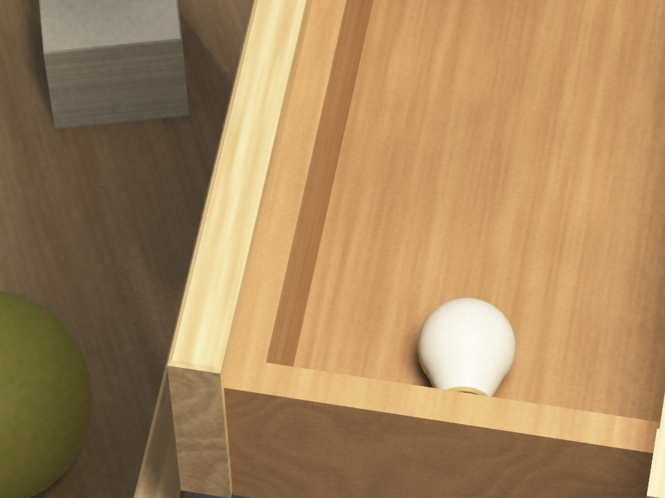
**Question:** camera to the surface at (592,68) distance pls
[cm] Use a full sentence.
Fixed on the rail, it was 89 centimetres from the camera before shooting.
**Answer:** The camera depth at the surface at (592,68) is 89 centimetres.

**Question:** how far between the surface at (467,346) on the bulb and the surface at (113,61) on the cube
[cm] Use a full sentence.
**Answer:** The 3D distance between the surface at (467,346) on the bulb and the surface at (113,61) on the cube comes to 46.3 centimetres.

